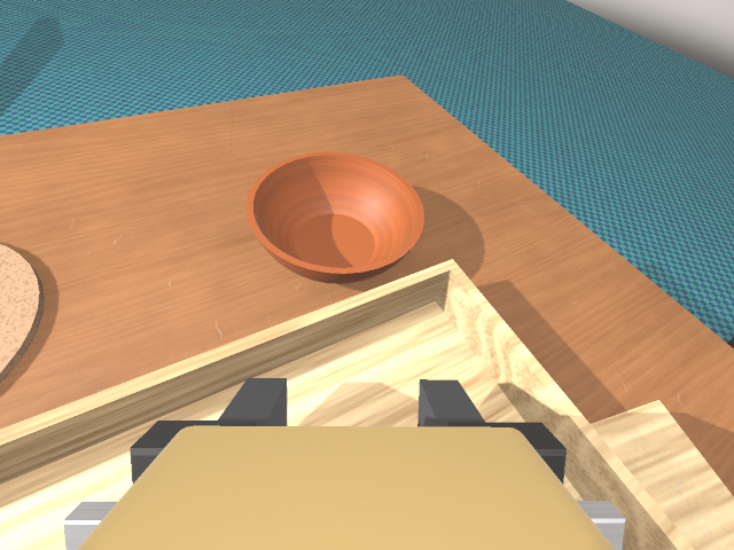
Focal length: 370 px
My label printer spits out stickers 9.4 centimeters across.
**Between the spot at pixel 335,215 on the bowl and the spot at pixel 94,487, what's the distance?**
I get 15.3 centimeters.

